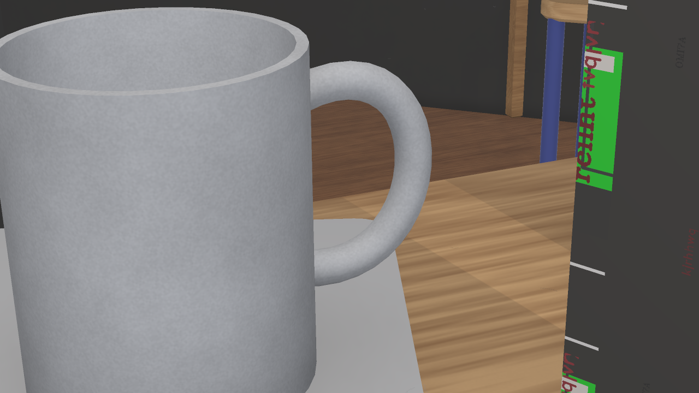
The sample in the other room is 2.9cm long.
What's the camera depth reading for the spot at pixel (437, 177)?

242cm.

